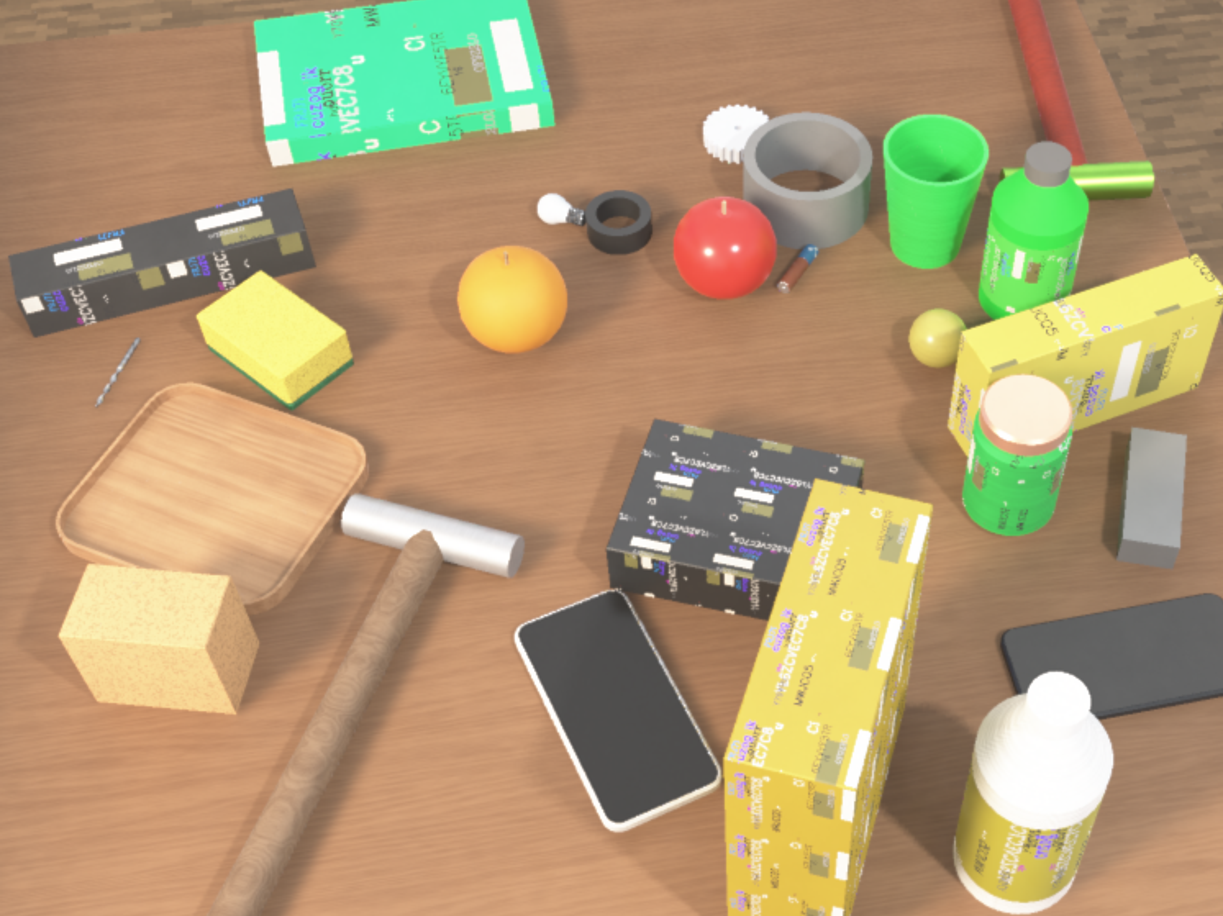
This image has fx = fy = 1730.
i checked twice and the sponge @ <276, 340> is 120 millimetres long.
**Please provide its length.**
120 millimetres

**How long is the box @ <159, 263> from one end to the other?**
About 247 millimetres

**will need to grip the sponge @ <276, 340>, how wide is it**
About 81 millimetres

